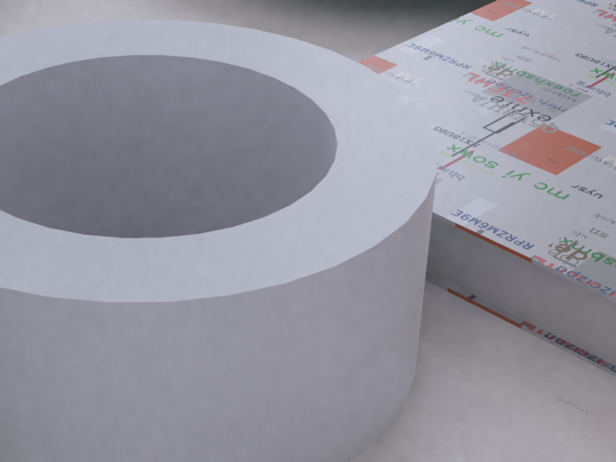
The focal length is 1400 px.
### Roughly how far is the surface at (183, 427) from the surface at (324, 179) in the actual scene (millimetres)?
~55 millimetres

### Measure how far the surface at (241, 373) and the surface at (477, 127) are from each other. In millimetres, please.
~132 millimetres

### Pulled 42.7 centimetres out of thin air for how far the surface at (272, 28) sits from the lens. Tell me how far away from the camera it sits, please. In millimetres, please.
~441 millimetres

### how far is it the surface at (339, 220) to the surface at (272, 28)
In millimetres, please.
~201 millimetres

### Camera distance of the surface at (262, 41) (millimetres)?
~315 millimetres

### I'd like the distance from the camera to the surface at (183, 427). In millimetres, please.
~241 millimetres

